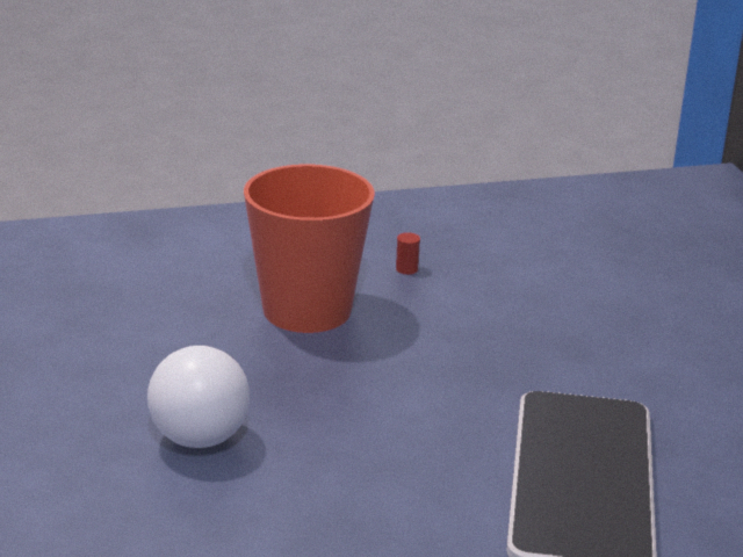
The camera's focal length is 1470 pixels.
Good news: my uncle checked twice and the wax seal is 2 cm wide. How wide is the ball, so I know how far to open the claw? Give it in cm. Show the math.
Depth ~ 80.9 cm
Endpoints: (148, 396), (249, 396)
Span in pixels = 249 - 148 = 101 px
True span = depth * span in pixels / focal length = 80.9 * 101 / 1470 = 5.6 cm
